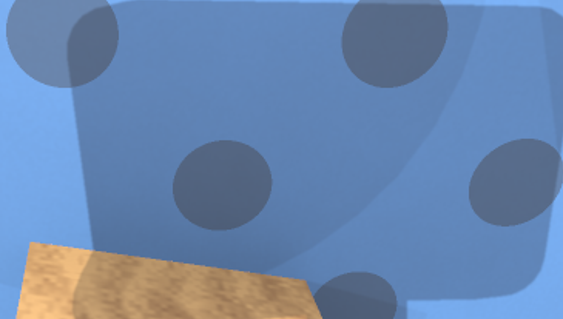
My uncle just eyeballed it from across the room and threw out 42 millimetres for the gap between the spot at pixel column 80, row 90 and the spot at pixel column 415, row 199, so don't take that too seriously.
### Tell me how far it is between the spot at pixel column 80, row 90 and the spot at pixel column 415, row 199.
That's roughly 50 millimetres.

